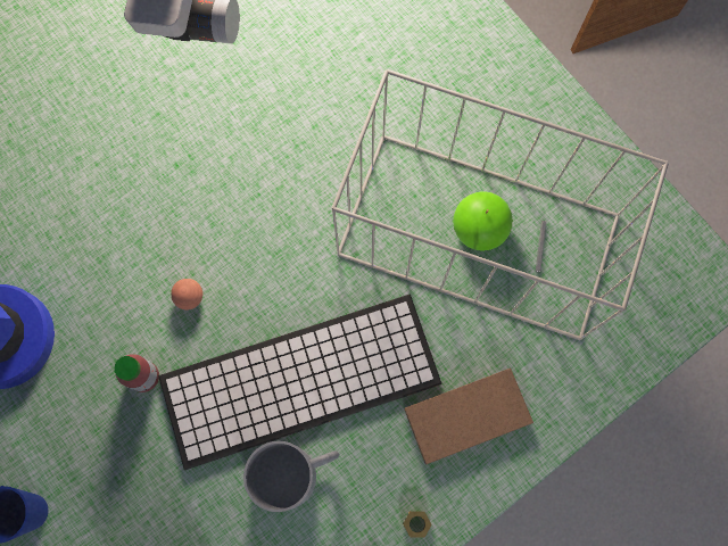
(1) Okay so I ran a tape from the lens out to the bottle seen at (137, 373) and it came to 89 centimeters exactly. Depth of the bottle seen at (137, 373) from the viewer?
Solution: 89 centimeters
